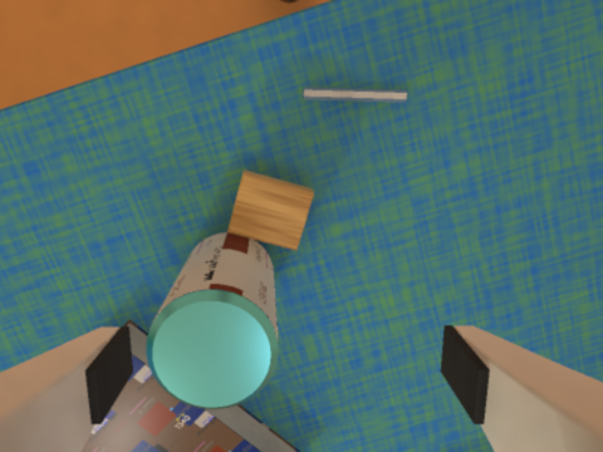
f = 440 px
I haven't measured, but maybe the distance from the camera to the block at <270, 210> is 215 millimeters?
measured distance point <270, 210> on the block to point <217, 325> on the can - 110 millimeters
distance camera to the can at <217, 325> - 210 millimeters
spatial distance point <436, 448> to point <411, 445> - 23 millimeters
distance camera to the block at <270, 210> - 301 millimeters
